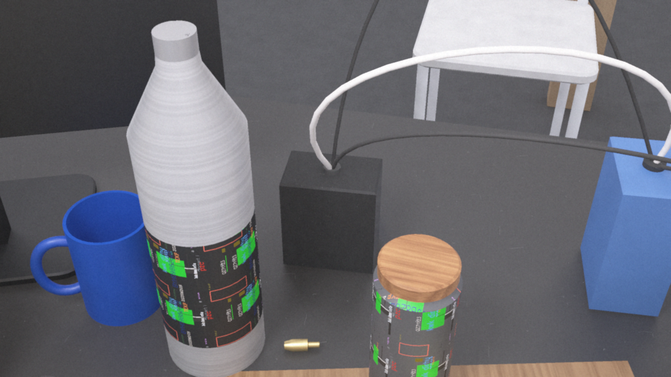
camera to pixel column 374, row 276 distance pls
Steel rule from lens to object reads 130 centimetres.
It's 130 centimetres, as stated.

